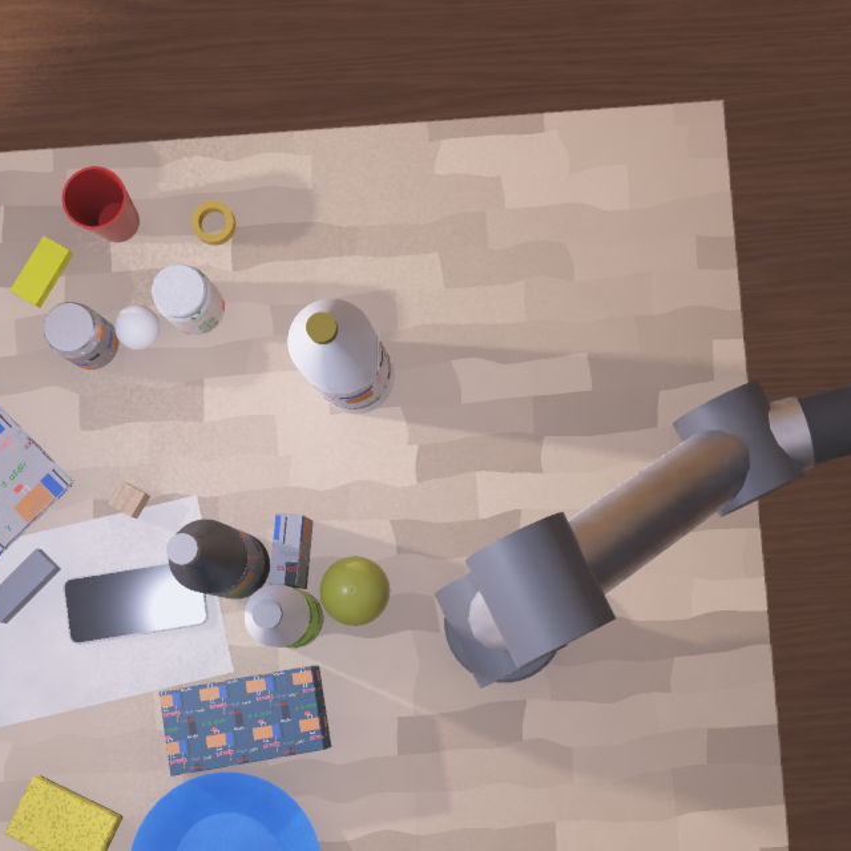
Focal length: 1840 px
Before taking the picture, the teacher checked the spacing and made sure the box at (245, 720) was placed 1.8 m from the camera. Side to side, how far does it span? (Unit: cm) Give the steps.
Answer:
Distance ≈ 180.0 cm (your figure)
Endpoints: (237, 678), (251, 760)
Apparent size = √((251 − 237)² + (760 − 678)²) = 83 px
Actual size = distance × apparent size / focal length = 180.0 × 83 / 1840 = 8.1 cm
